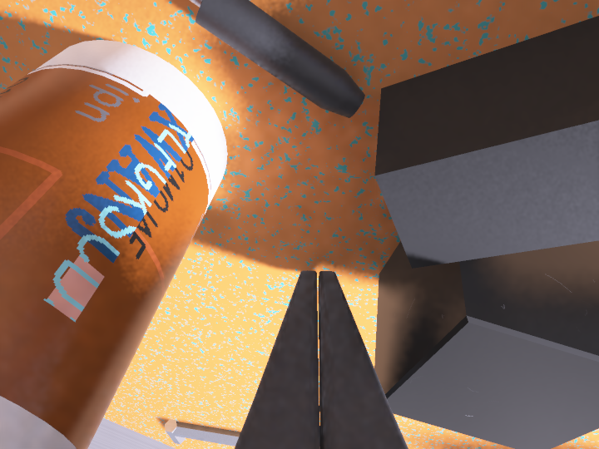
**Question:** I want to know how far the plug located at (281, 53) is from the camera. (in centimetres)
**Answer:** 8.9 centimetres.

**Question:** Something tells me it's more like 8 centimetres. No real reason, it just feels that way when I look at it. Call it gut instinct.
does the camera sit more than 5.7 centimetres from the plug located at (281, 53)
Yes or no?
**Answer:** Yes.

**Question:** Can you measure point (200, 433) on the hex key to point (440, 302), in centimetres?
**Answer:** 25.1 centimetres.

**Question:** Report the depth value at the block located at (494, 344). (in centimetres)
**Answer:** 8.3 centimetres.

